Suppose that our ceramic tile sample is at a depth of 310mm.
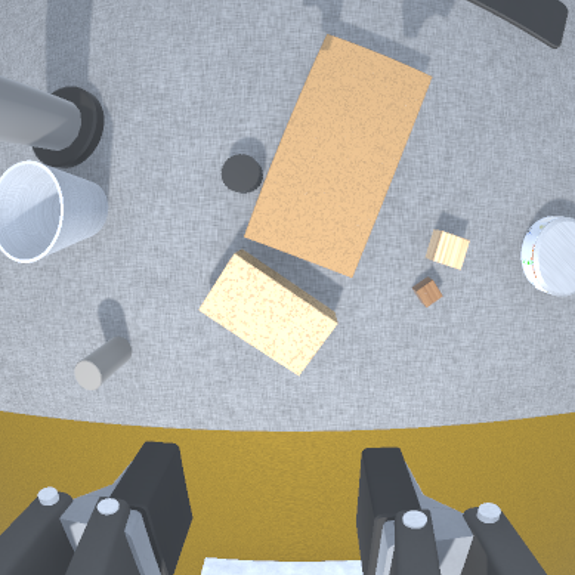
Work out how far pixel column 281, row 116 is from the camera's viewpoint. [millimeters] 377
